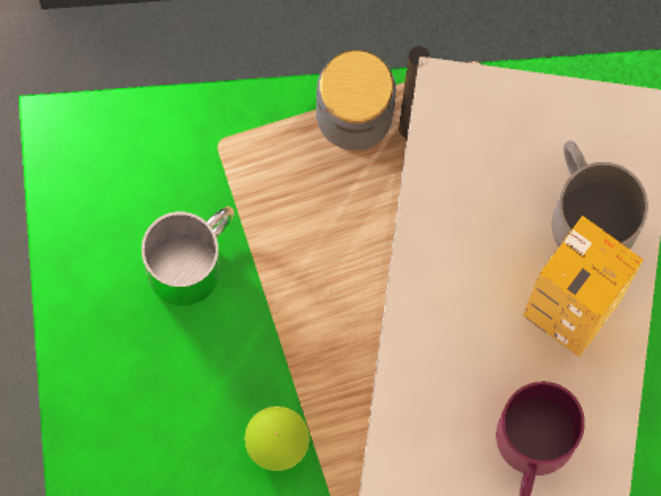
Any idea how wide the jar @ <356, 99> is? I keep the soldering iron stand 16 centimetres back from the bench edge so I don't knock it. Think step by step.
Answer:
Depth ~ 334.0 cm
Opposite edges: (317, 100), (394, 100)
Span in pixels = 394 - 317 = 77 px
Focal length ~ 3090 px
True span = depth * span in pixels / focal length = 334.0 * 77 / 3090 = 8.3 cm
